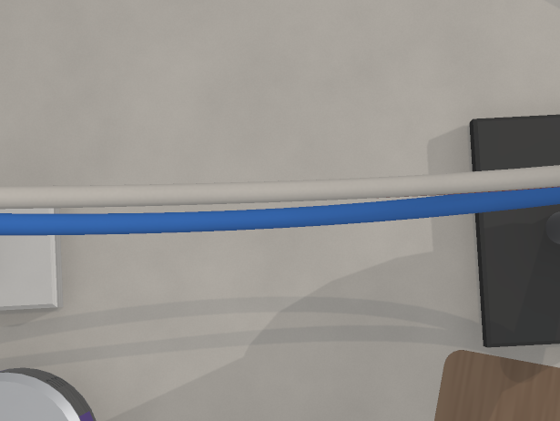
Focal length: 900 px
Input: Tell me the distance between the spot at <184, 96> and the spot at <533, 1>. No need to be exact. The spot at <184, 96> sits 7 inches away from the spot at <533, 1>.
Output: 7 inches.
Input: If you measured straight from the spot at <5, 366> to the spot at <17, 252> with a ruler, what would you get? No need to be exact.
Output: 2 inches.
